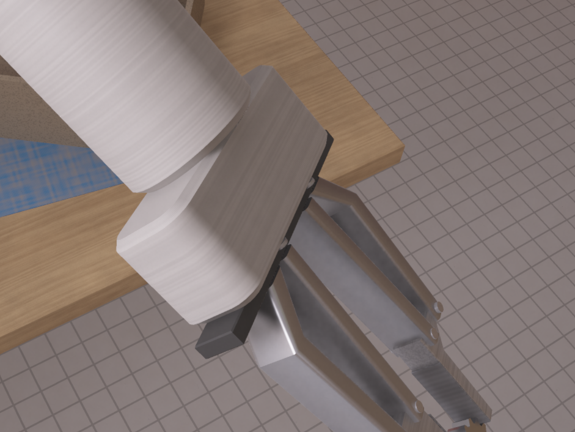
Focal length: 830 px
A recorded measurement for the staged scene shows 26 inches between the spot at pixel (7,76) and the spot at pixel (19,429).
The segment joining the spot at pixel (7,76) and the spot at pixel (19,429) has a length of 26 inches.
